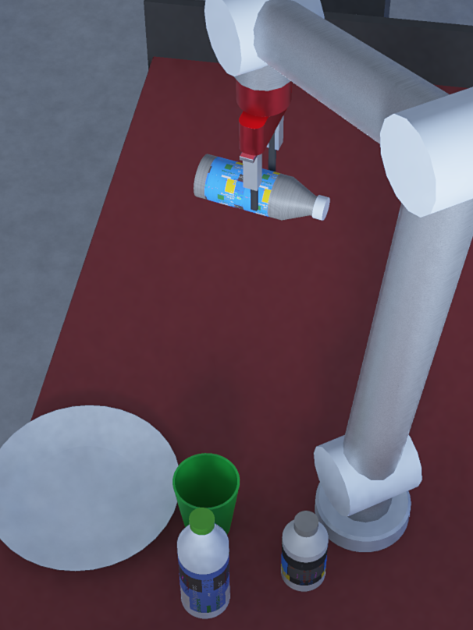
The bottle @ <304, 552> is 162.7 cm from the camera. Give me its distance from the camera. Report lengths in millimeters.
1627 millimetres
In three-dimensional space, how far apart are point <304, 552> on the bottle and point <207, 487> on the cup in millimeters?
About 183 millimetres
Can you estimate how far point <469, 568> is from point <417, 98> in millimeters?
About 753 millimetres
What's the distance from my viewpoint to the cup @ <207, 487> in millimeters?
About 1748 millimetres
